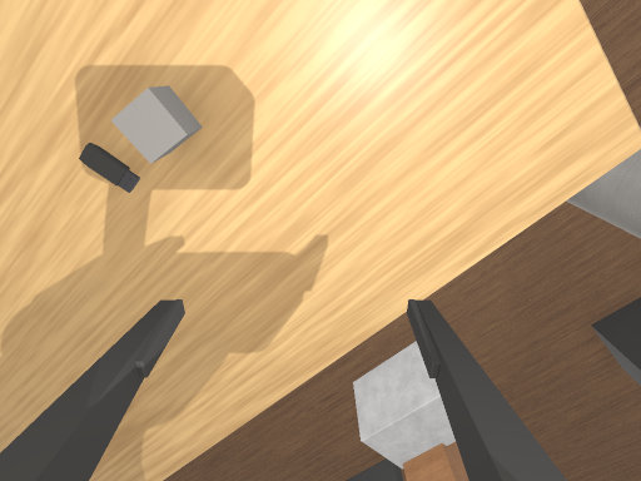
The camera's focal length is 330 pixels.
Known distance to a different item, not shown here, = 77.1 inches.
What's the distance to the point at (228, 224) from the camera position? Roughly 10.1 inches.
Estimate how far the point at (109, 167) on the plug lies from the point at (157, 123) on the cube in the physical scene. Roughly 2.4 inches.
